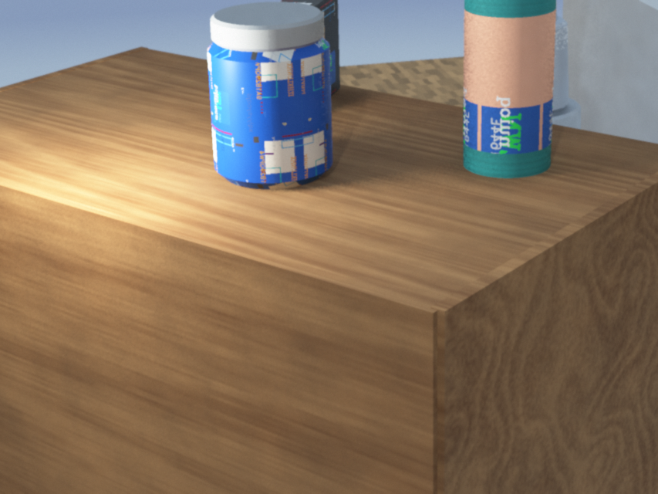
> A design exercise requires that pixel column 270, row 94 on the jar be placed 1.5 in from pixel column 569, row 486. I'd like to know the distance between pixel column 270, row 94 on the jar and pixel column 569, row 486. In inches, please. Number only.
11.1
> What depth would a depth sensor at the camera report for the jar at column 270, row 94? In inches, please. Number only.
31.1
